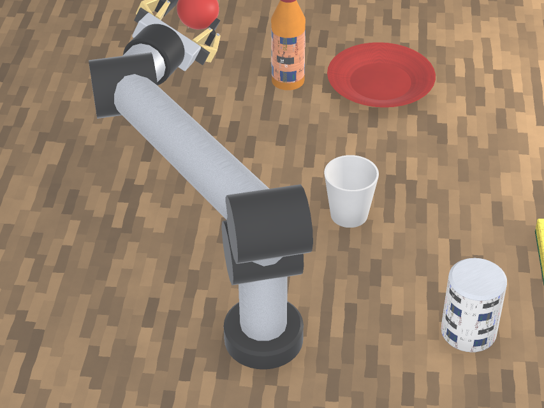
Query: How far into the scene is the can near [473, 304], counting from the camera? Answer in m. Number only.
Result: 1.43
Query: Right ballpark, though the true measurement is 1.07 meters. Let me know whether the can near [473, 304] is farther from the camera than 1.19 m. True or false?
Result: false
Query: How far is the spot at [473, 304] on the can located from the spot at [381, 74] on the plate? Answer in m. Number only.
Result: 0.46
